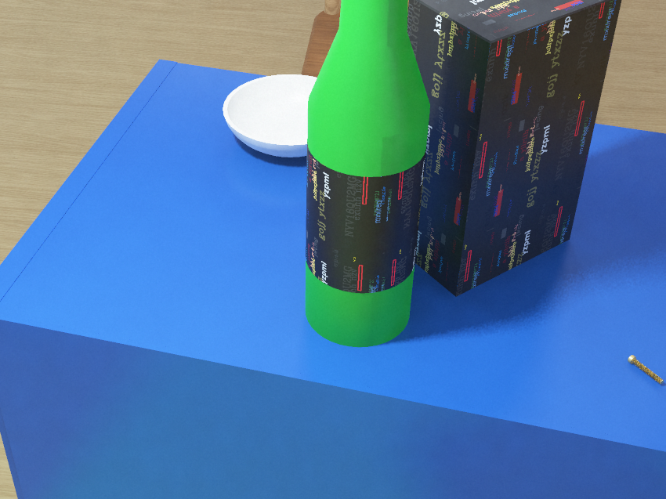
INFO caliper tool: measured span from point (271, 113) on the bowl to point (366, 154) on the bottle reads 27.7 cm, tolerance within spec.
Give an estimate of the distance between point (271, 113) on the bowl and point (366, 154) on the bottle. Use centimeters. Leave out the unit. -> 27.7
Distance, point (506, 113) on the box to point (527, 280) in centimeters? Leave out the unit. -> 12.7
